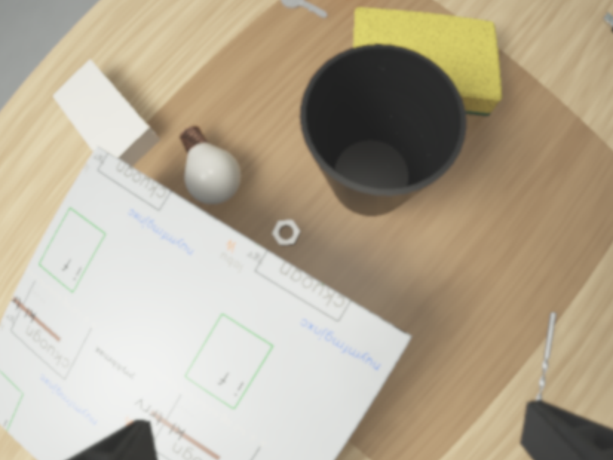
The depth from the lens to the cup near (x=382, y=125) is 30.5 cm.
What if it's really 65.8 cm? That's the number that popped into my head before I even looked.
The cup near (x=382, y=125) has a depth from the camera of 30.5 cm.
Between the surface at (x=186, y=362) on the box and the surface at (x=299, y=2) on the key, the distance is 29.1 cm.
